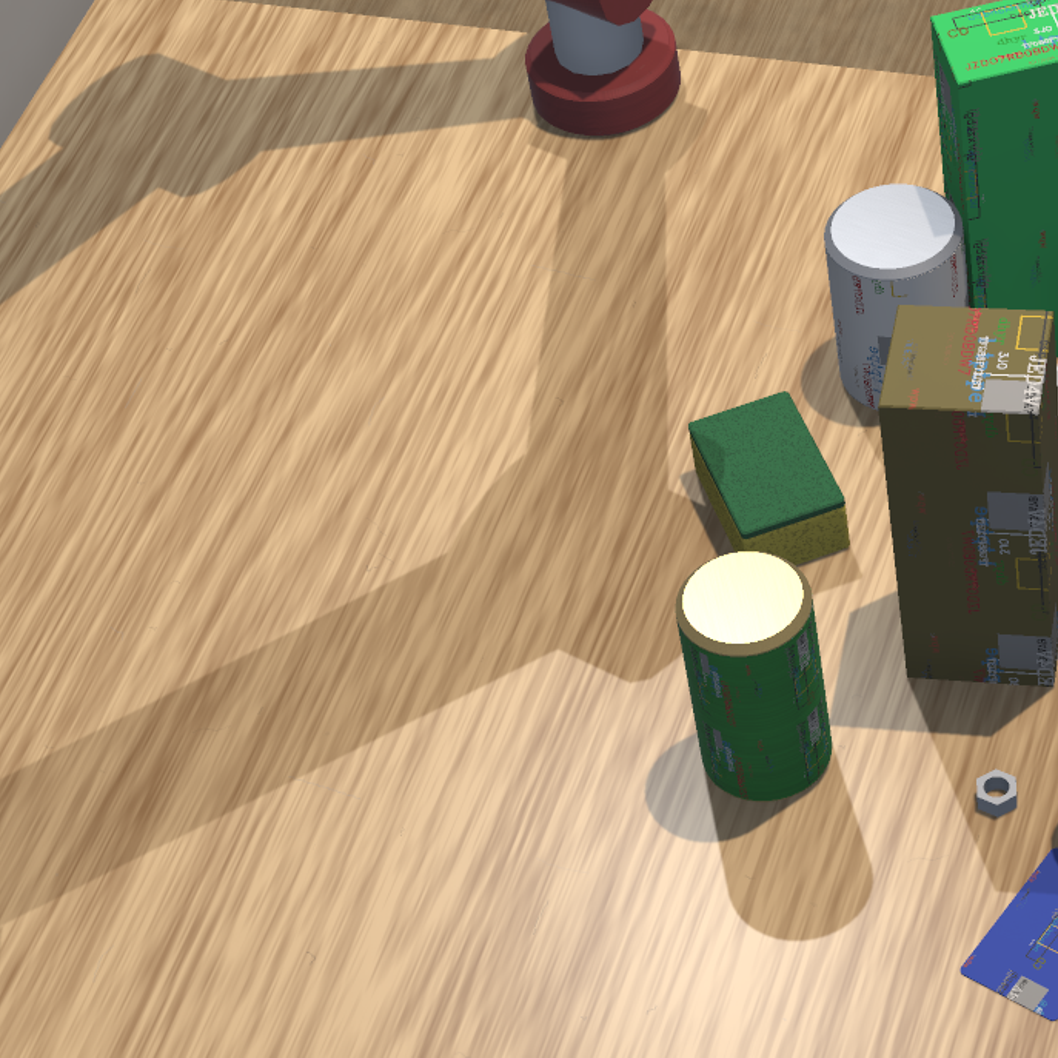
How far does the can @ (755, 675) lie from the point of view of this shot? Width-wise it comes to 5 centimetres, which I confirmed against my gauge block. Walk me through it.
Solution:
Actual size ≈ 5.0 cm (from the question)
Opposite edges: (689, 687), (821, 665)
Size in pixels = √((821 - 689)² + (687 - 665)²) = 134 px
Focal length ≈ 3370 px
Distance = focal length × actual size / size in pixels = 3370 × 5.0 / 134 = 125.7 cm
